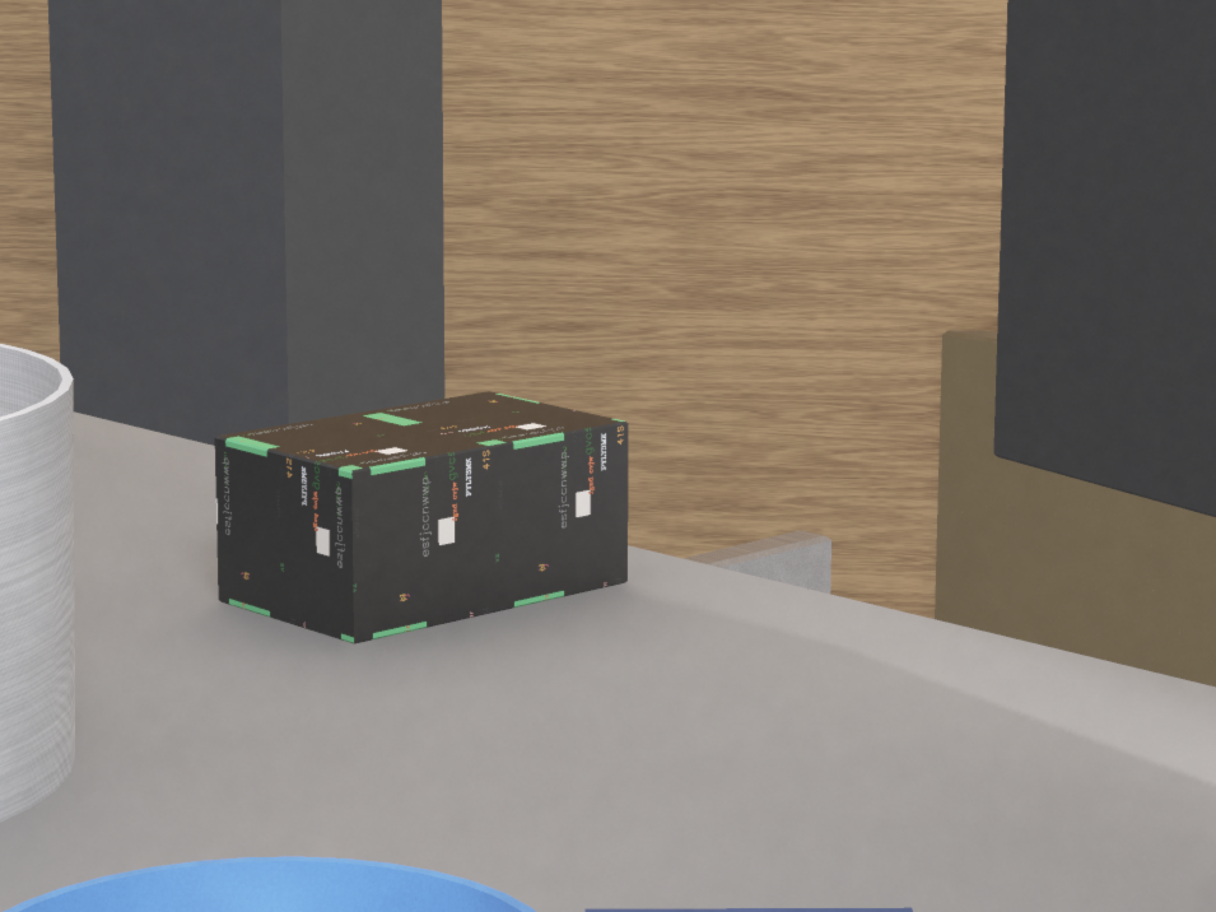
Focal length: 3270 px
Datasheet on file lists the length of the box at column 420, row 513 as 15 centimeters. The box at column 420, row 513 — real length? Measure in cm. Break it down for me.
Physical span = 15.0 cm, as given
There's nothing to calculate: the length is 15.0 cm.
